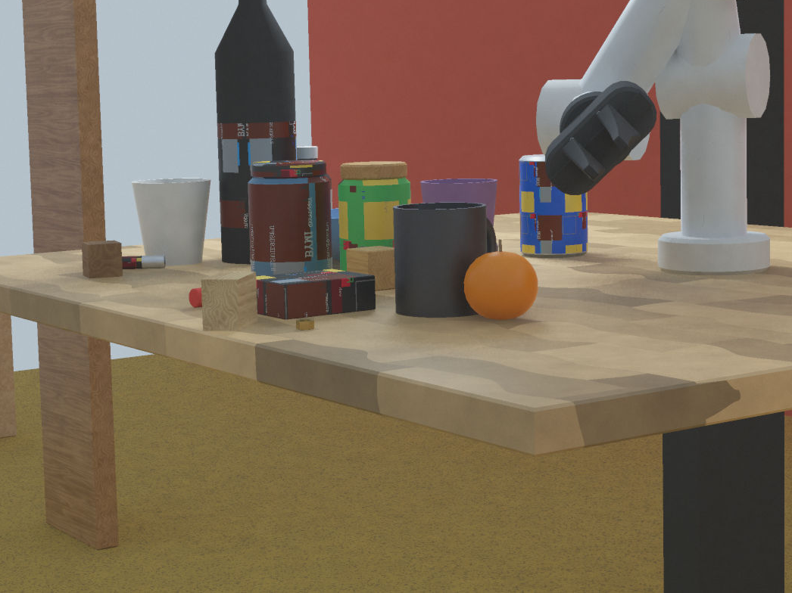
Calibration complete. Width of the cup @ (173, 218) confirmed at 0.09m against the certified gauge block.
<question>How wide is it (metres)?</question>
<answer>0.09m</answer>
